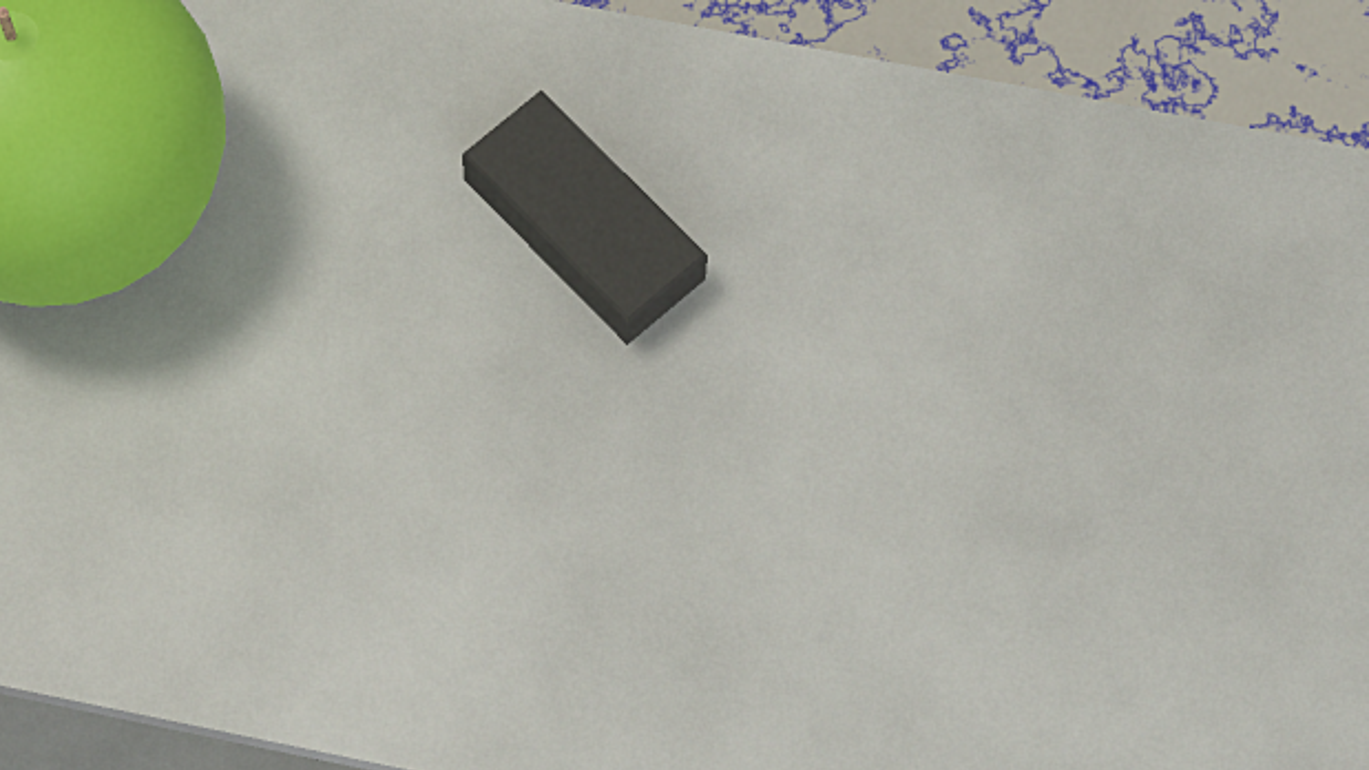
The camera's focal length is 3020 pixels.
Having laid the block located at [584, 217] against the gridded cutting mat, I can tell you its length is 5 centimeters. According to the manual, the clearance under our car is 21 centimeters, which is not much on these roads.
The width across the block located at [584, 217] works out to 2 centimeters.
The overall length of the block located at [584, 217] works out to 5 centimeters.
